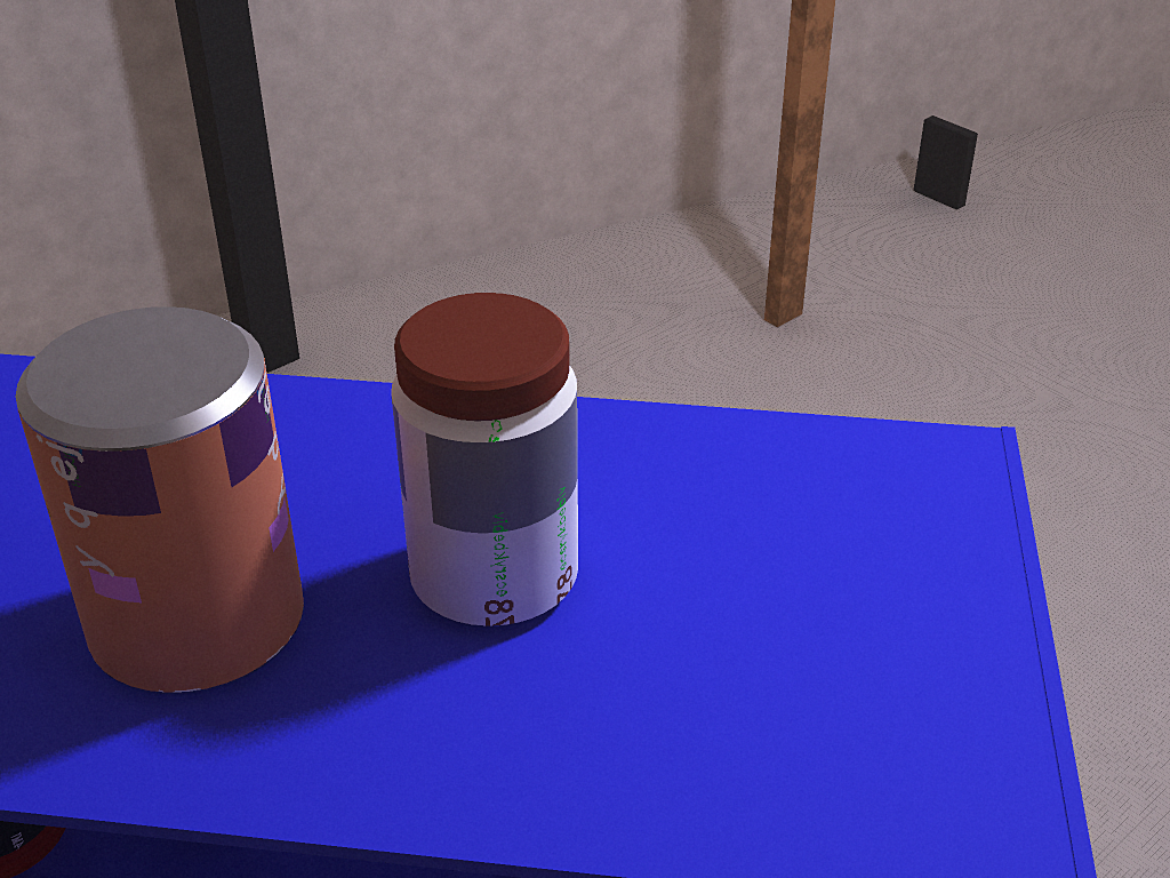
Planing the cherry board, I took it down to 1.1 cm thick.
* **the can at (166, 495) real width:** 7.2 cm
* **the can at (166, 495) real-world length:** 12.6 cm
